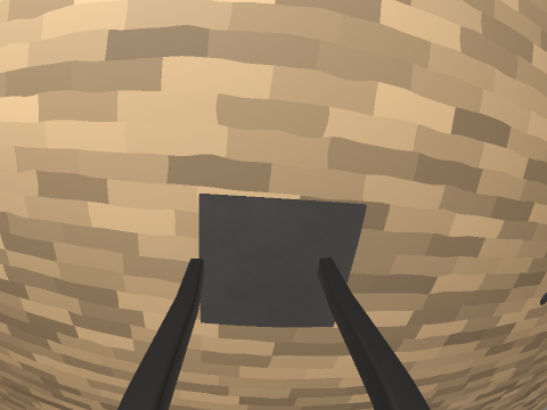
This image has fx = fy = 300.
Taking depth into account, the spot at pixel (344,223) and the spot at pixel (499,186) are 129 mm apart.
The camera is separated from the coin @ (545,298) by 239 mm.
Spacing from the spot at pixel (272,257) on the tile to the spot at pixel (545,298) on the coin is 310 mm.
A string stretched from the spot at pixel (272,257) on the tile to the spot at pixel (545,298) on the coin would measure 310 mm.
